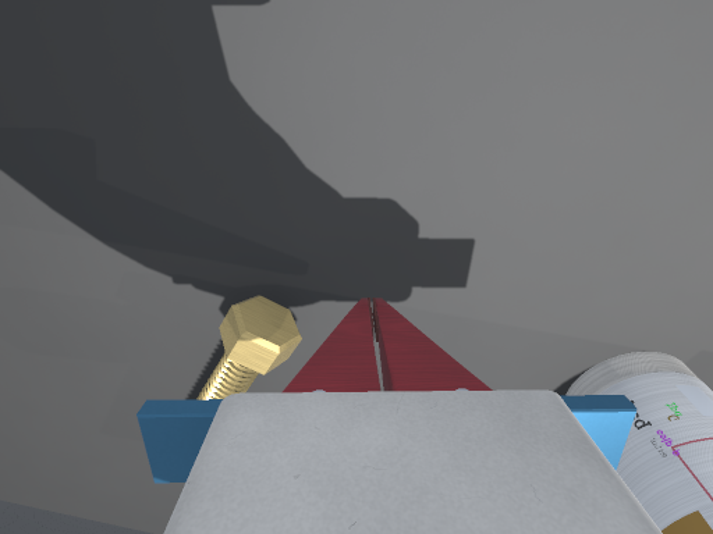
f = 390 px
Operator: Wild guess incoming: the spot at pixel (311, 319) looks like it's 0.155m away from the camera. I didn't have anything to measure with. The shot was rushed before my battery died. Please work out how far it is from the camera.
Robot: ~0.198m
